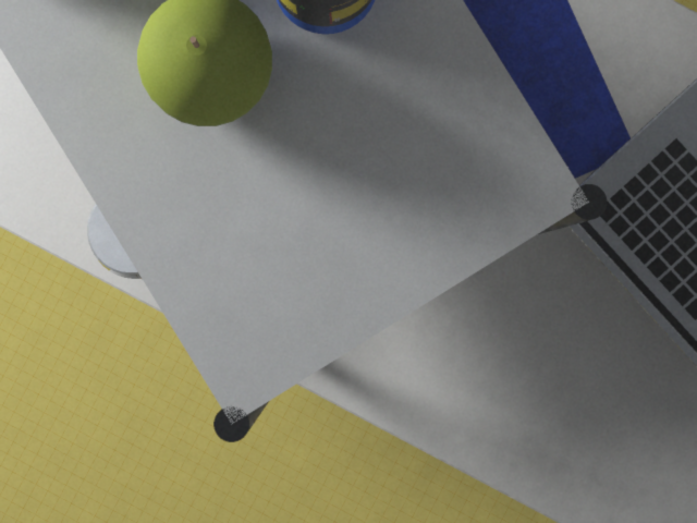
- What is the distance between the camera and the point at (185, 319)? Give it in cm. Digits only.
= 49.8
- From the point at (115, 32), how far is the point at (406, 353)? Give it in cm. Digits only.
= 64.2
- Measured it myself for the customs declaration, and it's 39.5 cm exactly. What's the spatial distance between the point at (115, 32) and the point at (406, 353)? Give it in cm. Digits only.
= 39.5
